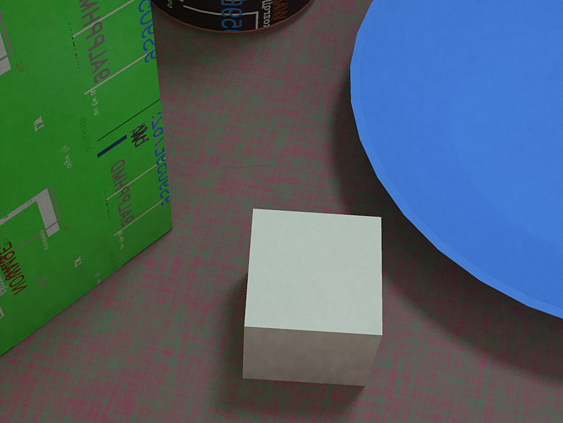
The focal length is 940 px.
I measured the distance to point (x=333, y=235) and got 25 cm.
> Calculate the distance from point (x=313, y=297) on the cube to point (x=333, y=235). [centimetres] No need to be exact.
It comes to 2 cm.
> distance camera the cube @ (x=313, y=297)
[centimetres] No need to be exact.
The camera is 24 cm from the cube @ (x=313, y=297).
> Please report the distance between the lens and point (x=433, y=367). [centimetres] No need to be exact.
27 cm from the camera.
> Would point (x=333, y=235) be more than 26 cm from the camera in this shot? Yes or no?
no
